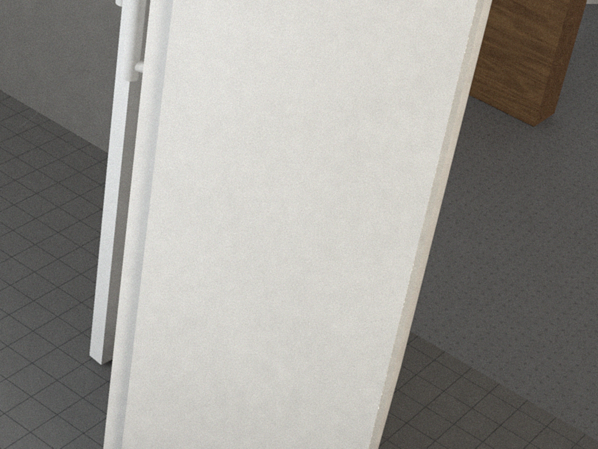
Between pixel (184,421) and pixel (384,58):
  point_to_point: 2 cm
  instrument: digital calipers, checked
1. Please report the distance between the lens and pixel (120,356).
Maybe 96.9 cm.
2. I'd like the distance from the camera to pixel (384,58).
About 80.3 cm from the camera.
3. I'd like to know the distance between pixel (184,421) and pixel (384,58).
I think there's been a mix-up: it looks like 30.3 cm, not 2 cm.
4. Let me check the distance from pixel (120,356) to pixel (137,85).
Around 18.5 cm.
